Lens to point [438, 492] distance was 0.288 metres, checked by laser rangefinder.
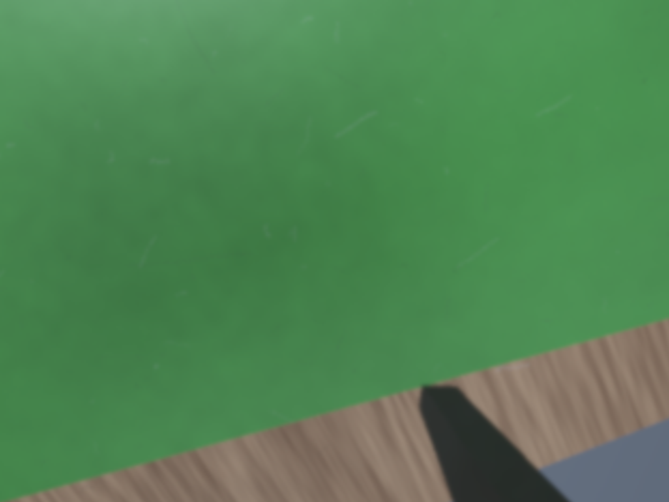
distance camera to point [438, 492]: 0.288 metres
